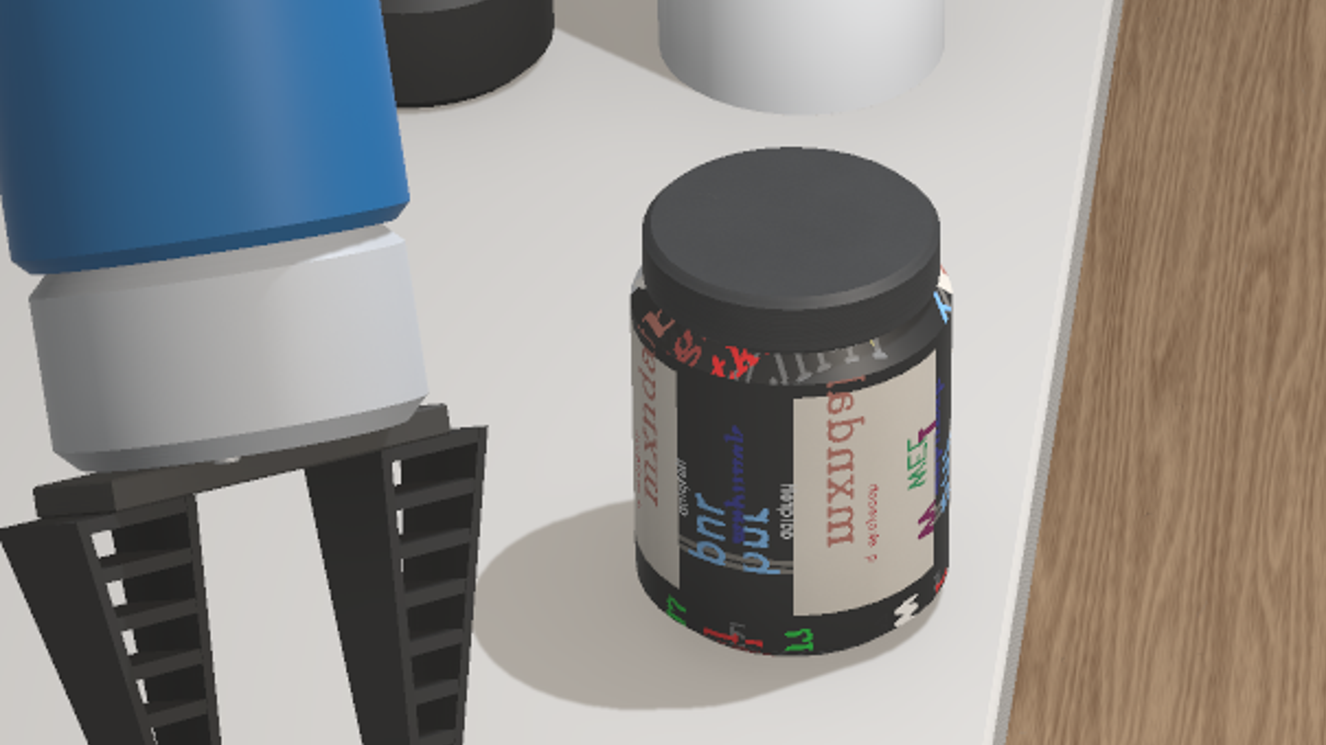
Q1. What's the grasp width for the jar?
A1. 0.07 meters.

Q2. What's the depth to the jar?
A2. 1.37 meters.

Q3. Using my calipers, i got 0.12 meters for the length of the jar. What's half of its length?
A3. 0.06 meters.

